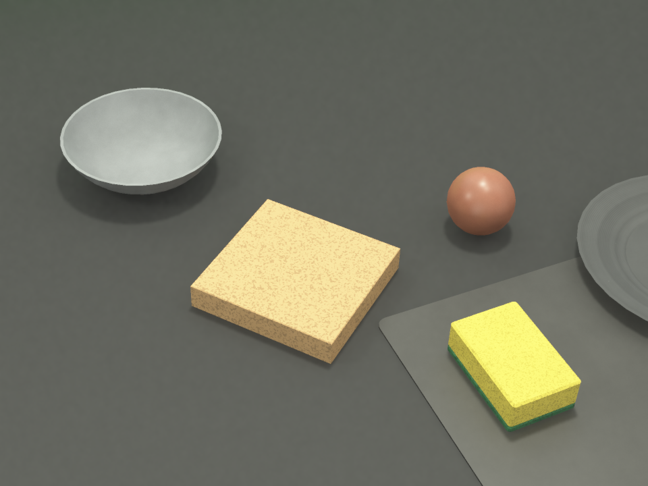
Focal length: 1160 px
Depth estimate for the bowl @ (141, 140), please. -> About 1.239 m.
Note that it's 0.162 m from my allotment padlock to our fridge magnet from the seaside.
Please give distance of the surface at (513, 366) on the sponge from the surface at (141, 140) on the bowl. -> Around 0.489 m.
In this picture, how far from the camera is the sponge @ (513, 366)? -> It's 0.977 m away.
